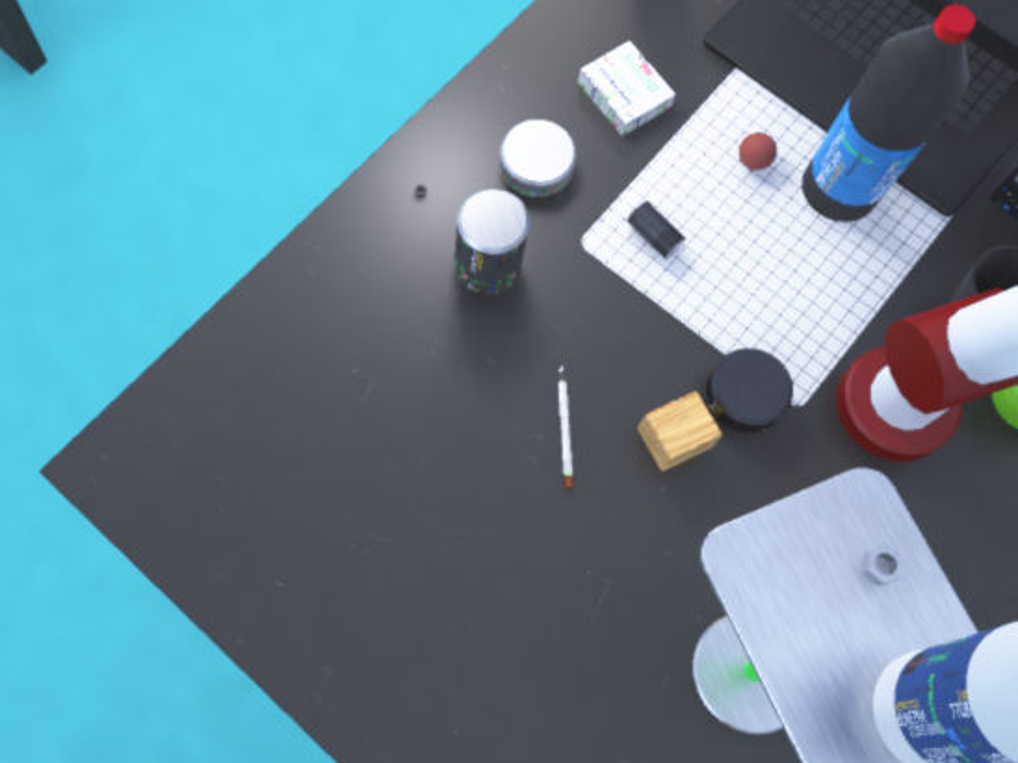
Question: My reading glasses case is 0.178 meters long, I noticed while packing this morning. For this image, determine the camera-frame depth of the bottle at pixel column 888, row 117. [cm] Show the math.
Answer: Physical size ≈ 8.3 cm
Edges: (859, 86), (927, 137)
Apparent size = √((927 − 859)² + (137 − 86)²) = 85 px
Focal length ≈ 1180 px
Distance from the camera = focal length × physical size / apparent size = 1180 × 8.3 / 85 = 115.2 cm
